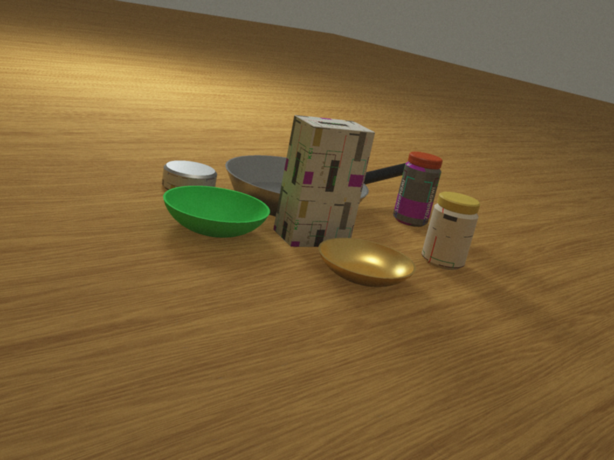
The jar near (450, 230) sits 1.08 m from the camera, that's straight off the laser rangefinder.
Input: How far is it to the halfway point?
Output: Going by the figure you gave, it's 0.54 m.
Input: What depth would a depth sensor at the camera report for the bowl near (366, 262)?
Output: The camera is 1.052 m from the bowl near (366, 262).
